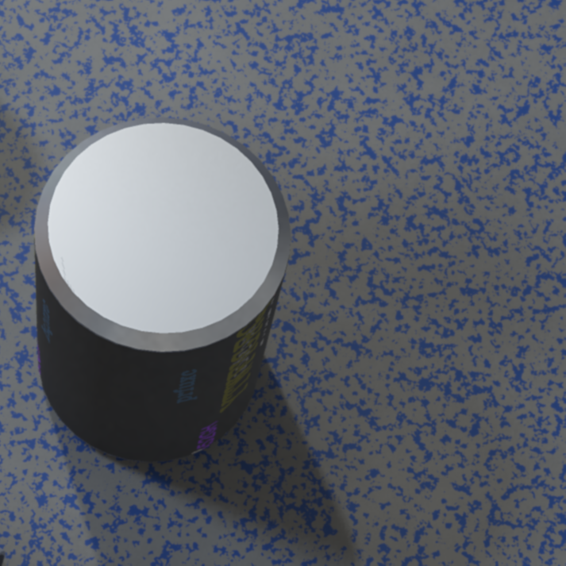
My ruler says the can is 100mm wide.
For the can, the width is 100mm.
